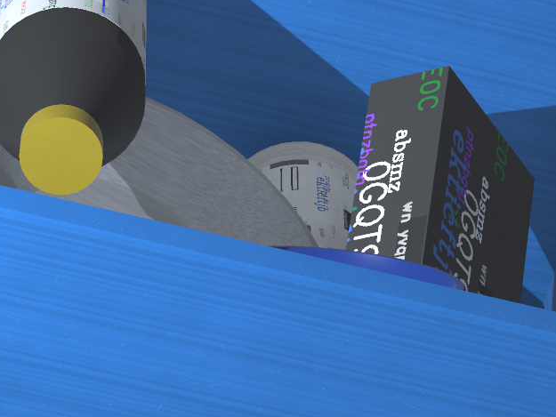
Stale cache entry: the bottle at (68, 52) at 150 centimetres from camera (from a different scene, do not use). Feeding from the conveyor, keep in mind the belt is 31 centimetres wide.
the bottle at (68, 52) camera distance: 125 centimetres.
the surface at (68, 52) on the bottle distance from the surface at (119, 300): 11 centimetres.
